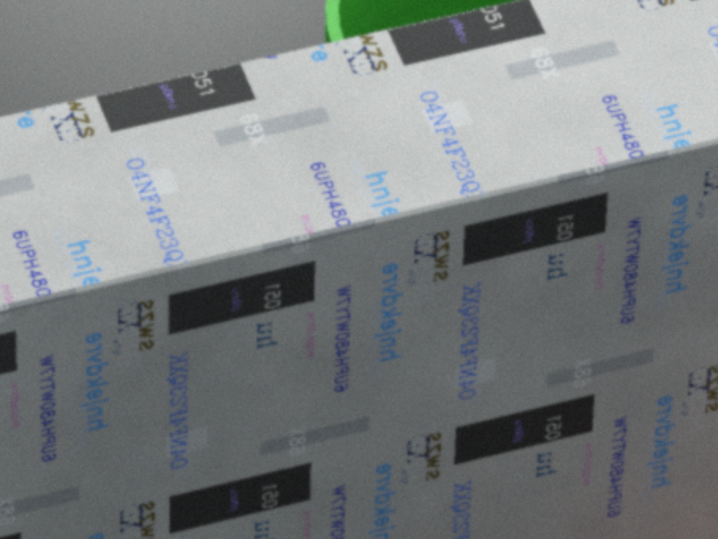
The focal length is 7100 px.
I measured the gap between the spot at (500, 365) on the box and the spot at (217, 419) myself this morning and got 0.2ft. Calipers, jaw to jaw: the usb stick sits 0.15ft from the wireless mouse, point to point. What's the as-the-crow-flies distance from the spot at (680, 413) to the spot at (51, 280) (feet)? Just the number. 0.5
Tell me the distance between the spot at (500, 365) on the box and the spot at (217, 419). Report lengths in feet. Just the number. 0.2
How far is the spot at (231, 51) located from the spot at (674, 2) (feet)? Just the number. 0.8
